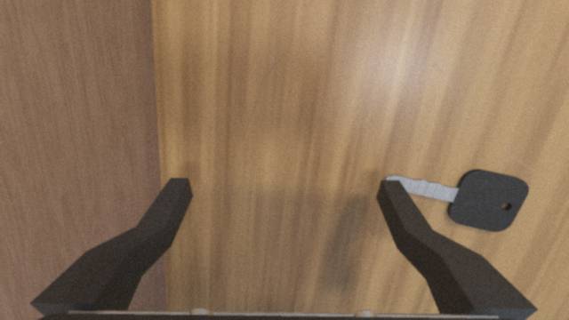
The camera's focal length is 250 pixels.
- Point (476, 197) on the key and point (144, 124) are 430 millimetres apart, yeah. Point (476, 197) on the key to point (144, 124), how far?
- Measured in 3D, the distance from point (476, 197) on the key to point (144, 124) is 430 millimetres.
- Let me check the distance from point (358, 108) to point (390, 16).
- In the real scene, point (358, 108) and point (390, 16) are separated by 41 millimetres, point to point.
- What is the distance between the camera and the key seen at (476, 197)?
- The distance from the camera to the key seen at (476, 197) is 124 millimetres.
